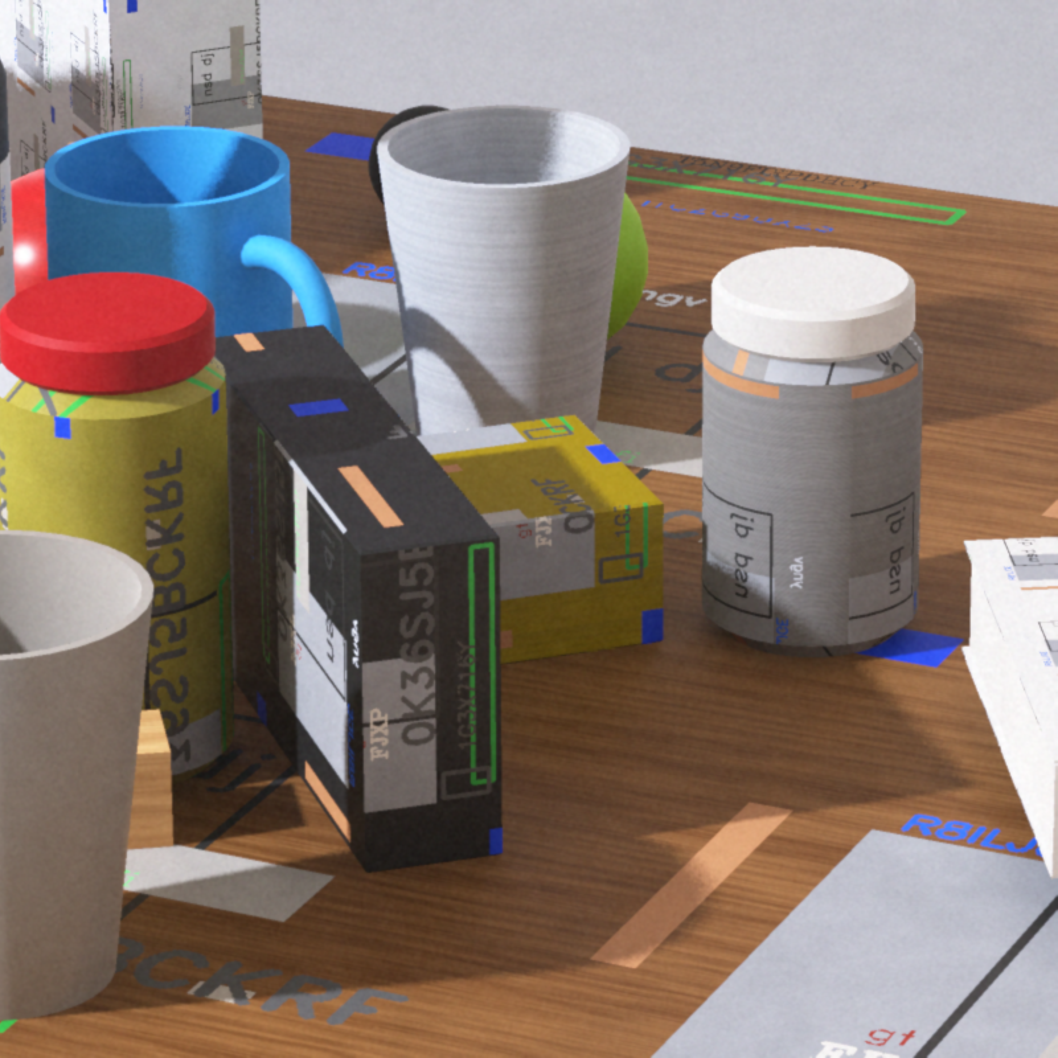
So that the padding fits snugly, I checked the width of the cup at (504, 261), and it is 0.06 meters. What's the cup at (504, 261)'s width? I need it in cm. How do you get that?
True size = 6.0 cm, as given
Answer: 6.0 cm
